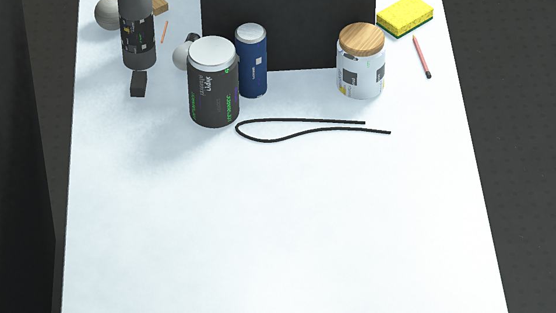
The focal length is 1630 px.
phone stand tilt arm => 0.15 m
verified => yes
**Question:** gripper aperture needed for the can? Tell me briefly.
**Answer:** roughly 0.05 m

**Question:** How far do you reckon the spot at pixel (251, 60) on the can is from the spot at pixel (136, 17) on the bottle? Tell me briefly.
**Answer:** approx 0.22 m

